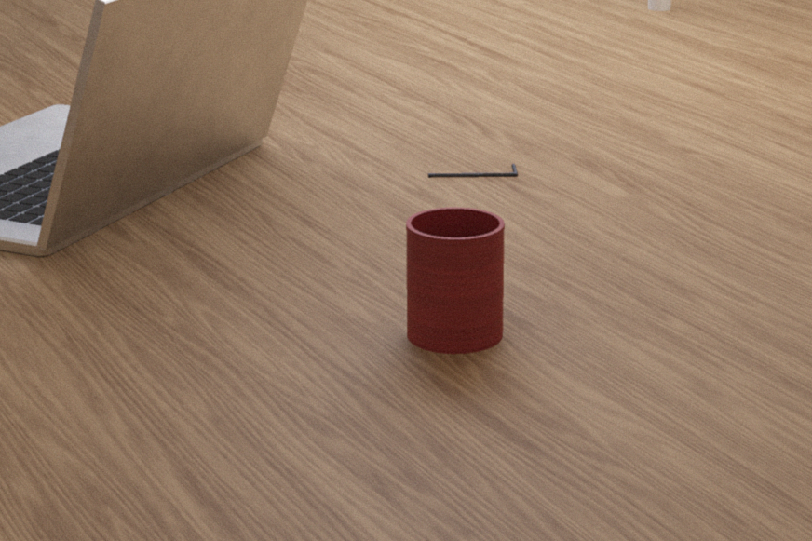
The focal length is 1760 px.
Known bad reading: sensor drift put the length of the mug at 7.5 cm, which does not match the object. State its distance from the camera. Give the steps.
True span ≈ 10.3 cm
Edge pixels: (455, 207), (455, 353)
Apparent span = 353 − 207 = 146 px
Depth = focal length × true span / apparent span = 1760 × 10.3 / 146 = 124.2 cm
